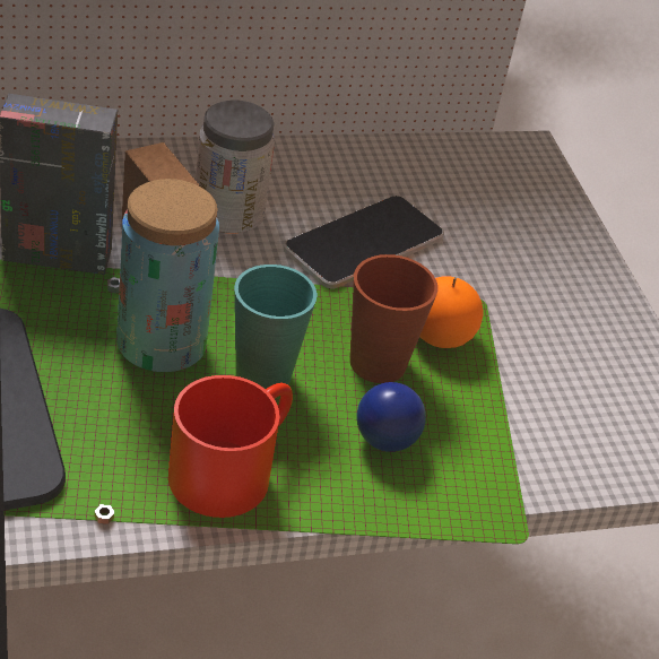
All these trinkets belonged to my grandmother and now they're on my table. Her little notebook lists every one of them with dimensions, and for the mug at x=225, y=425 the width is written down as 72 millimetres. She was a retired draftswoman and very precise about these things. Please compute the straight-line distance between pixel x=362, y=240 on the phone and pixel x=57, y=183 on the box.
282 millimetres

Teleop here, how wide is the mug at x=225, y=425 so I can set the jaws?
72 millimetres

